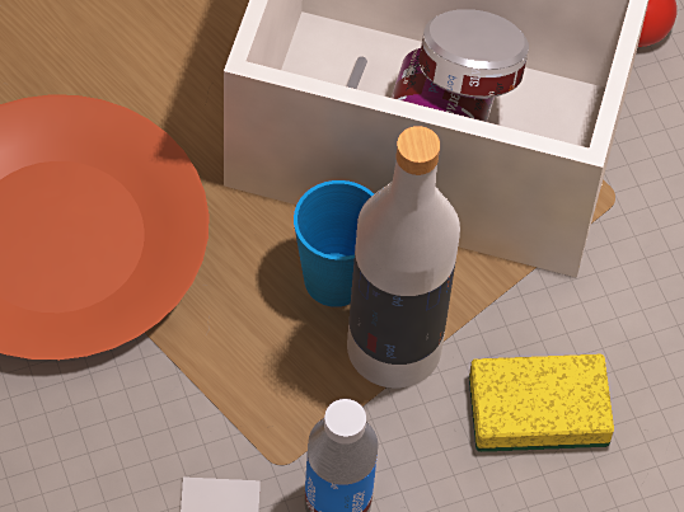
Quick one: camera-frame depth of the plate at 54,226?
2.12 meters, roughly.

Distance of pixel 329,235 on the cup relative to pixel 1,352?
Close to 0.28 meters.

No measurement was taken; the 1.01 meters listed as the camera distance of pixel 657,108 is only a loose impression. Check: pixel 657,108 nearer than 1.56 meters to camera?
no

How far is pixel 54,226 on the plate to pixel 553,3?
Close to 0.45 meters.

